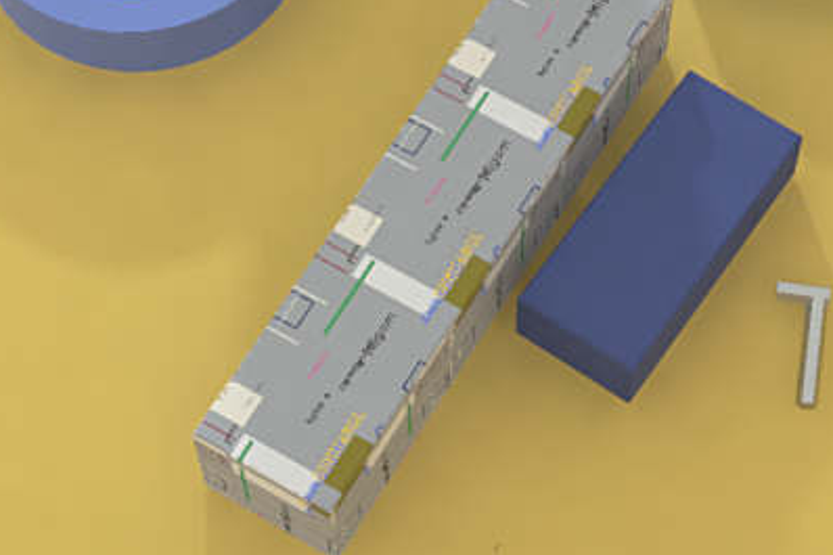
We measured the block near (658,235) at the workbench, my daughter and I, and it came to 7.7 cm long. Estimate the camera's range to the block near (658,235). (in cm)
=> 62.9 cm from the camera.
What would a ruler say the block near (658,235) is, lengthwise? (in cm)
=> Using the given value, 7.7 cm.
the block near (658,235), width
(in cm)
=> 3.5 cm
